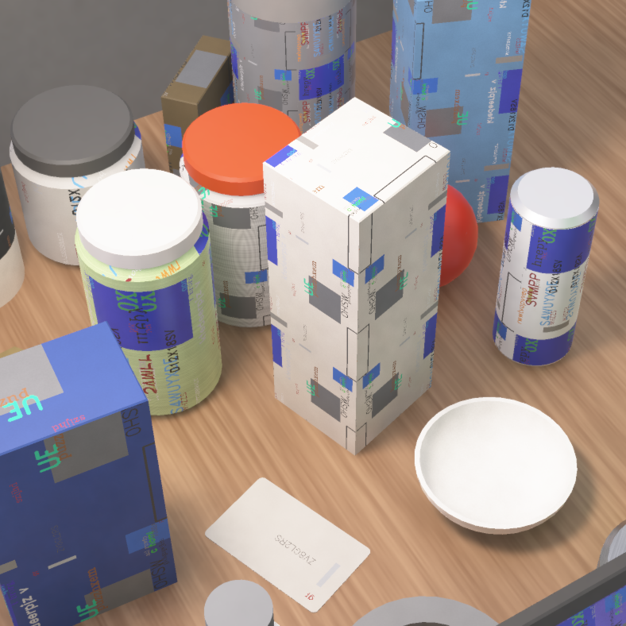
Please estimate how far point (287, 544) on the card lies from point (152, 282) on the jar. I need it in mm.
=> 175 millimetres
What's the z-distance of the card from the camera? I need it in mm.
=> 813 millimetres
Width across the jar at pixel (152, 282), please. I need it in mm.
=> 76 millimetres
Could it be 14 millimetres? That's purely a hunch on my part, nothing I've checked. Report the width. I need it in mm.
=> 76 millimetres
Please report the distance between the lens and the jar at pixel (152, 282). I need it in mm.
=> 782 millimetres
